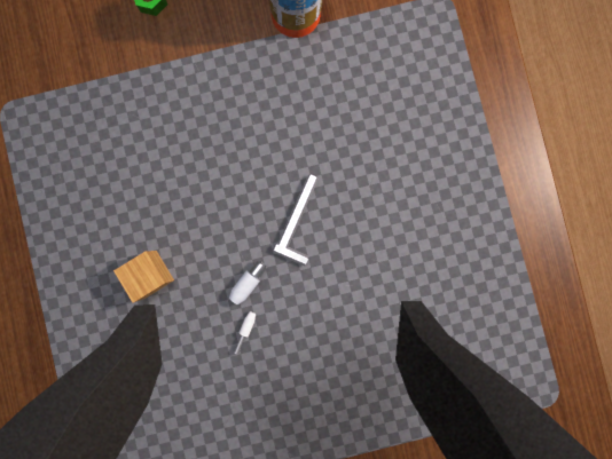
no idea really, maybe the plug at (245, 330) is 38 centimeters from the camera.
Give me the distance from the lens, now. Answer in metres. 0.403
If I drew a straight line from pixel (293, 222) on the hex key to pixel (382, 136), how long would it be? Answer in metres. 0.111
